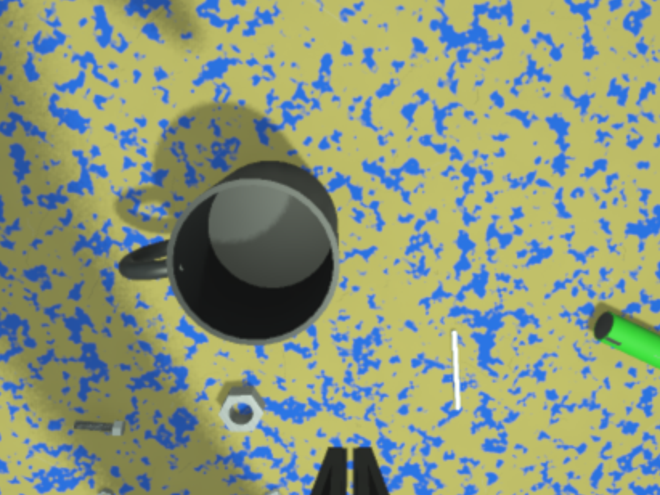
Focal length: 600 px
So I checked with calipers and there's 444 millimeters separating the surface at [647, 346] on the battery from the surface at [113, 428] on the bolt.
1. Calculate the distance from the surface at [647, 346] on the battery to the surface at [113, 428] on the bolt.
444 millimeters
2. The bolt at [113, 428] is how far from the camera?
around 514 millimeters
